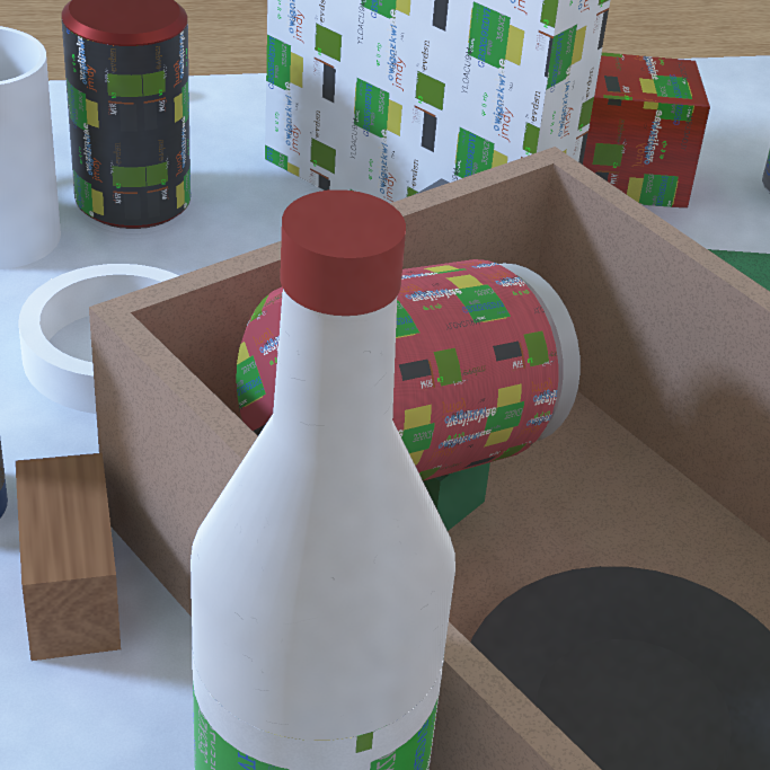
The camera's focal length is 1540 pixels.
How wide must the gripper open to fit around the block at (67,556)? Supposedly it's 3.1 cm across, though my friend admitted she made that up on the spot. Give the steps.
Depth ≈ 62.1 cm
Endpoints: (20, 560), (112, 552)
Size in pixels = sqrt((112 - 20)^2 + (560 - 552)^2) = 92 px
True size = depth * size in pixels / focal length = 62.1 * 92 / 1540 = 3.7 cm
